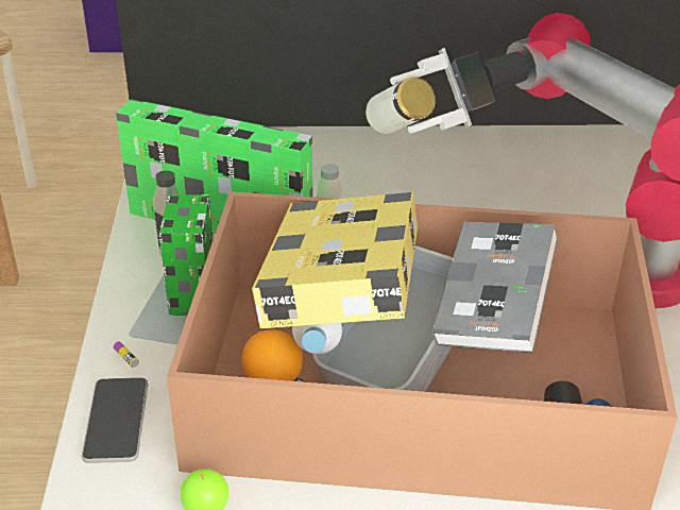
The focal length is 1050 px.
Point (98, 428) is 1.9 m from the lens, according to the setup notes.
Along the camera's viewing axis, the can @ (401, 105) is 2.2 m out.
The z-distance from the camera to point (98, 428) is 1.9 m.
